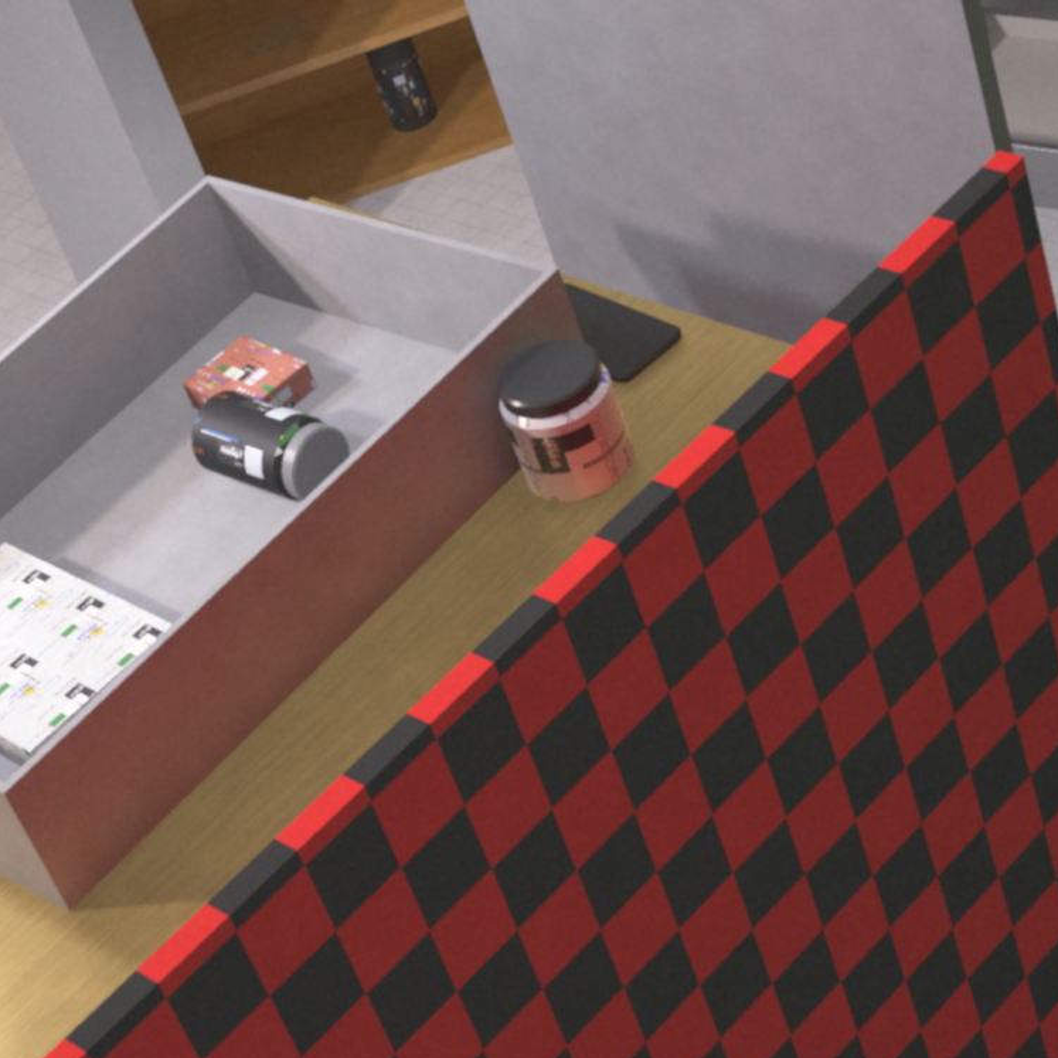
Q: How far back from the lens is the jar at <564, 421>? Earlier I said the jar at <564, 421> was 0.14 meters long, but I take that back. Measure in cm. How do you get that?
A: True size ≈ 12.0 cm
Endpoints: (538, 344), (590, 497)
Apparent size = sqrt((590 - 538)^2 + (497 - 344)^2) = 162 px
Focal length ≈ 3080 px
Depth = focal length * true size / apparent size = 3080 * 12.0 / 162 = 228.1 cm
